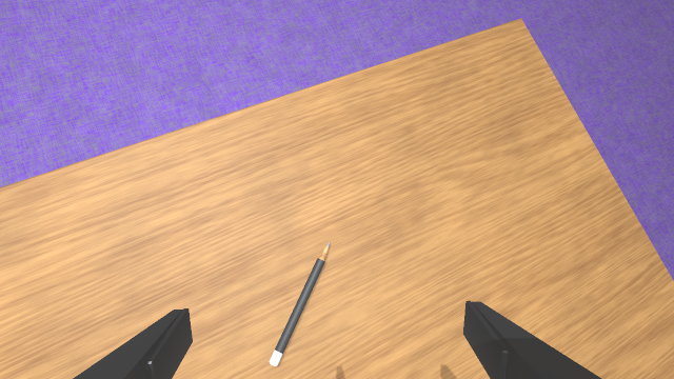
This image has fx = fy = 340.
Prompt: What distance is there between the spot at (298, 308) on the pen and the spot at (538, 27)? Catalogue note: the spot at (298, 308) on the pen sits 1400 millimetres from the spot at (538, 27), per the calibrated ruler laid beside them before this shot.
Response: 1400 millimetres.

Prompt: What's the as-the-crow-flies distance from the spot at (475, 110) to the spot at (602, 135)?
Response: 1158 millimetres.

